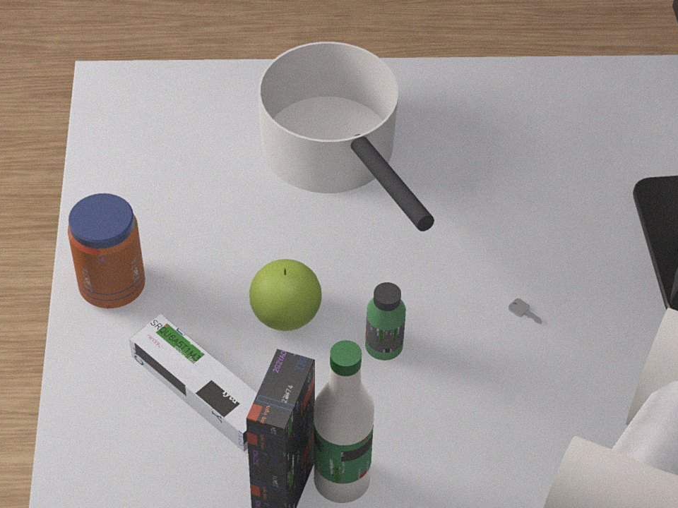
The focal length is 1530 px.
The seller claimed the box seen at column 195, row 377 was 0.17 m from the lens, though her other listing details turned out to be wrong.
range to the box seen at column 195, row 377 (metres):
1.66
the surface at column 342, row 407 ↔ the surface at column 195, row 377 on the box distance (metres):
0.24
